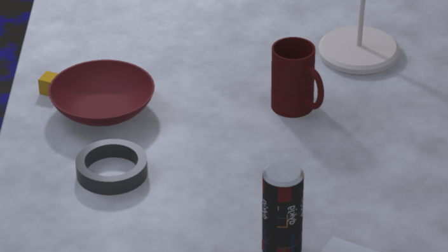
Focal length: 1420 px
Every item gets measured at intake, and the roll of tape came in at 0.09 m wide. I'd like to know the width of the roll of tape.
0.09 m

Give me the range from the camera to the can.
About 1.63 m

